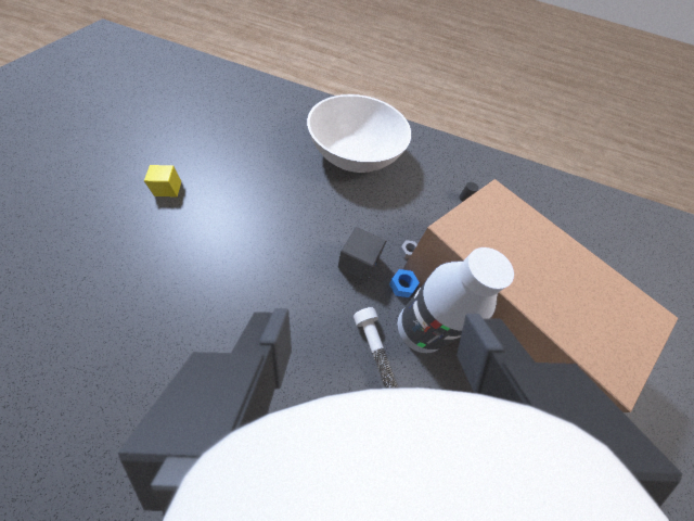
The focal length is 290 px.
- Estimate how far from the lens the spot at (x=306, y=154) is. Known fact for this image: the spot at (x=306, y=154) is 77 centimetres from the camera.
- 77 centimetres
